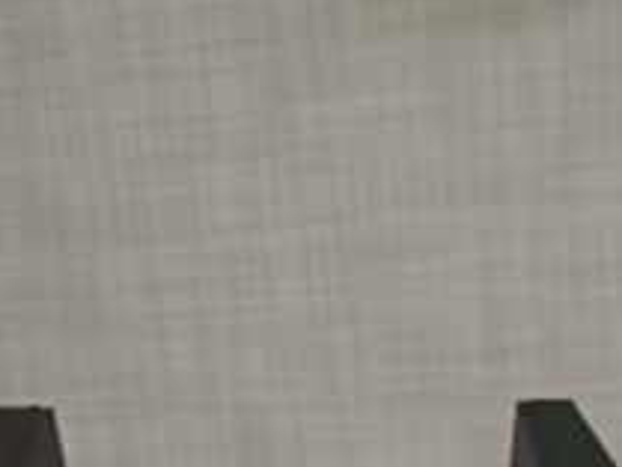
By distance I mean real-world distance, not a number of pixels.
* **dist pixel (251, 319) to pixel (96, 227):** 5.5 centimeters
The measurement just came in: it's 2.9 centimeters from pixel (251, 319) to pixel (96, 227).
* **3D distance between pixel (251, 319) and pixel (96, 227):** 2.9 centimeters
